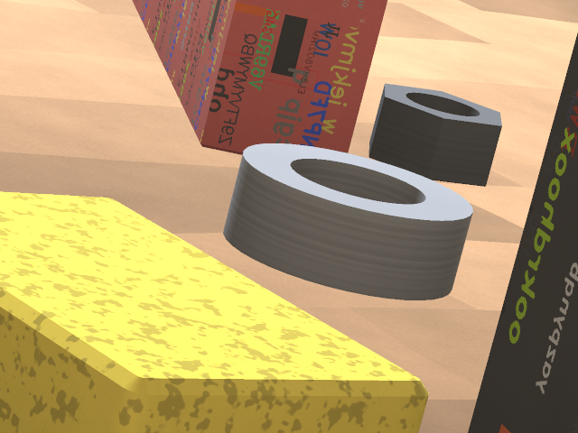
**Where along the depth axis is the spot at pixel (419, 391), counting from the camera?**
21.2 inches

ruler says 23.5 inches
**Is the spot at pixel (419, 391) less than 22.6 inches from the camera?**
no

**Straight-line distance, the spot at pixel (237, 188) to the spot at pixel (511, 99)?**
11.7 inches

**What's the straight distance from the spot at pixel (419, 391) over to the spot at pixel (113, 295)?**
2.3 inches

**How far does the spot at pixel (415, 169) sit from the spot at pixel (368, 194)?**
4.2 inches

